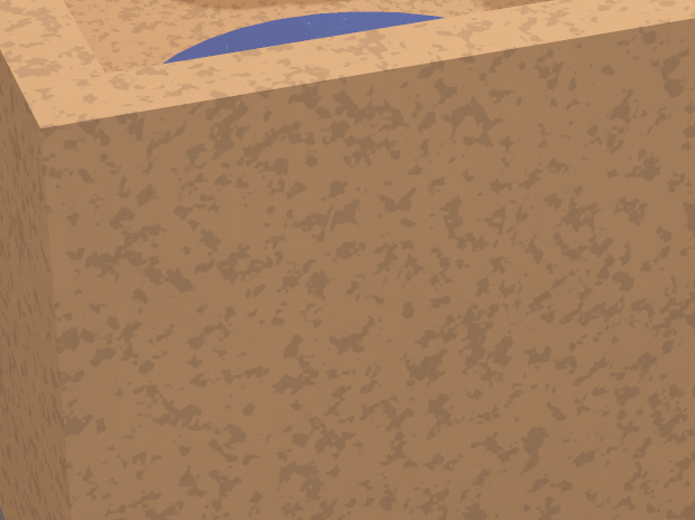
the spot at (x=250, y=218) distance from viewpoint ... 0.351 metres
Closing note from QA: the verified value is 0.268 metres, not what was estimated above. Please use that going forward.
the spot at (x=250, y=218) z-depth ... 0.268 metres
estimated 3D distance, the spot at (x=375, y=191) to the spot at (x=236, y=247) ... 0.018 metres
